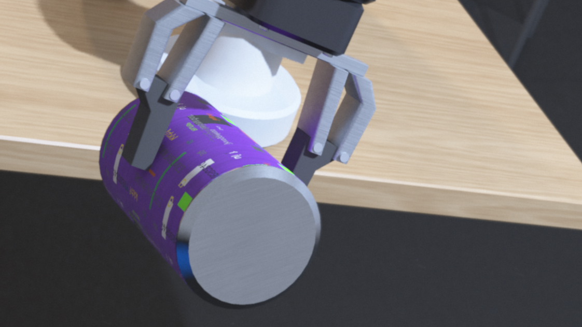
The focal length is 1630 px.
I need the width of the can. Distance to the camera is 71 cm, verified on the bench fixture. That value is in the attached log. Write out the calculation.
Distance = 71.0 cm (as stated)
Opposite edges: (153, 244), (264, 149)
Span in the image = sqrt((264 - 153)^2 + (244 - 149)^2) = 146 px
Real span = distance * span in the image / focal length = 71.0 * 146 / 1630 = 6.4 cm
